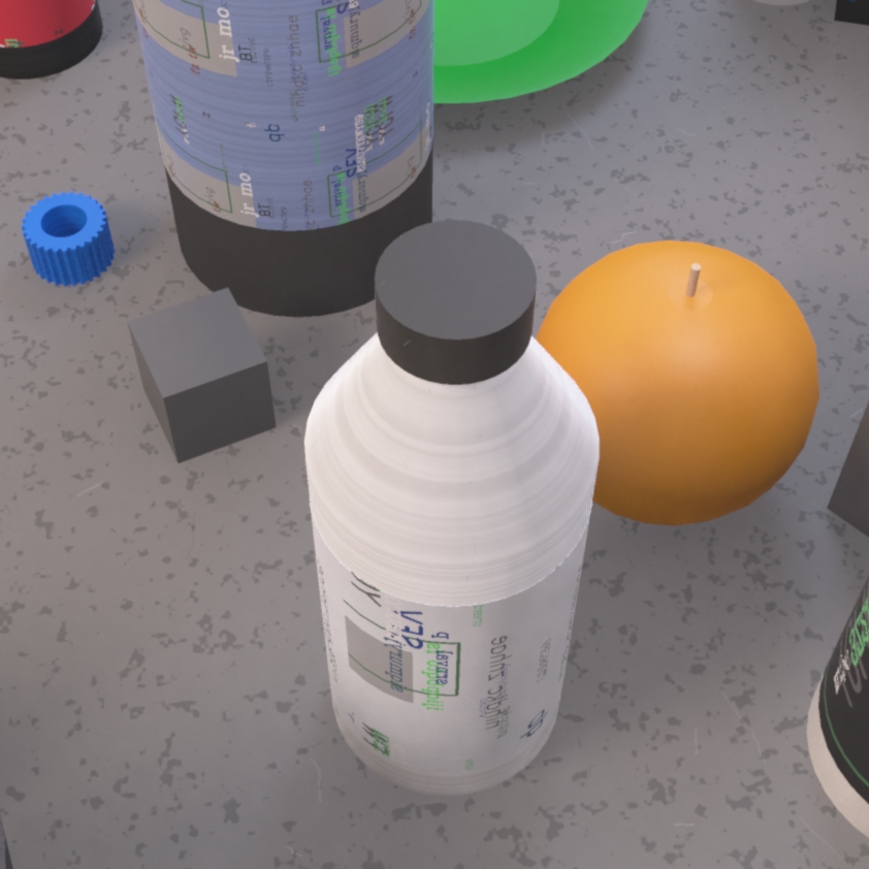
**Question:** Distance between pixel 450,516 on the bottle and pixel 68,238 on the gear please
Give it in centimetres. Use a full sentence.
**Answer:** The distance from pixel 450,516 on the bottle to pixel 68,238 on the gear is 24.3 centimeters.

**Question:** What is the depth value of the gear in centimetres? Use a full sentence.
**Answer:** Measured from the camera, the gear is 48.6 centimeters away.

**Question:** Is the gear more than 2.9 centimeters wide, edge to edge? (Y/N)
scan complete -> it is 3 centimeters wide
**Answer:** Y

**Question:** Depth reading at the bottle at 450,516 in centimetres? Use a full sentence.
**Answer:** The range from the camera to the bottle at 450,516 is 31.8 centimeters.

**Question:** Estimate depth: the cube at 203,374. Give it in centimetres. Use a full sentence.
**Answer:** The distance from the camera to the cube at 203,374 is 46.9 centimeters.

